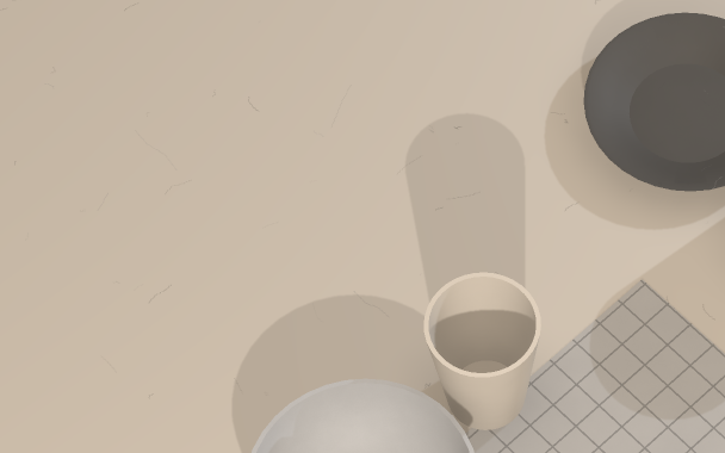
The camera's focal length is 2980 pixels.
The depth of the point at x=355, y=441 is 1.94 metres.
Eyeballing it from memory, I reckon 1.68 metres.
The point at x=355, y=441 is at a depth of 1.94 metres.
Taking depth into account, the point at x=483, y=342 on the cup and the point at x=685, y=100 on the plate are 0.24 metres apart.
